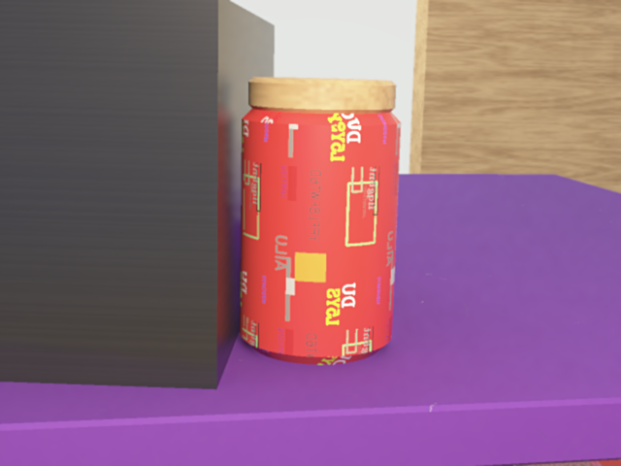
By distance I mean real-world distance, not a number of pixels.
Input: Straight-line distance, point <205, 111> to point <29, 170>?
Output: Roughly 8 centimeters.
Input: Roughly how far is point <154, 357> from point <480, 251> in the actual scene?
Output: Roughly 37.2 centimeters.
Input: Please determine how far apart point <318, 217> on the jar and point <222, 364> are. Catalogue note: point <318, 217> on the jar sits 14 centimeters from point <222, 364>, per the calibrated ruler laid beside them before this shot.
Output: 14 centimeters.
